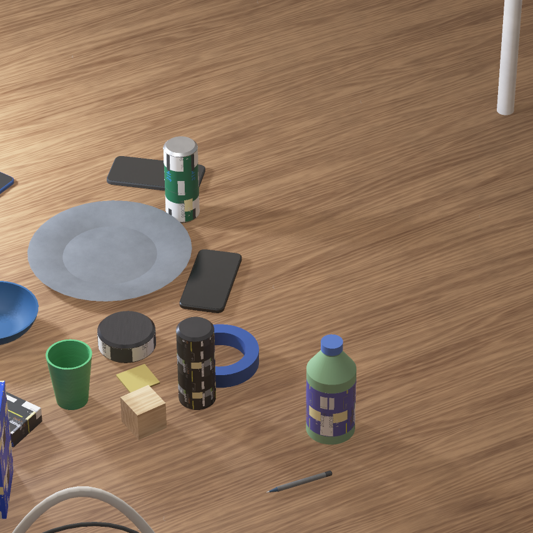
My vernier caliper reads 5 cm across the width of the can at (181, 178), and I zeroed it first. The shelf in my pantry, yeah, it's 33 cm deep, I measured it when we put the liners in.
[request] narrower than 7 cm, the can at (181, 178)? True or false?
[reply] True
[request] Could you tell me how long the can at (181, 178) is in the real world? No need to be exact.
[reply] It's 14 cm long.
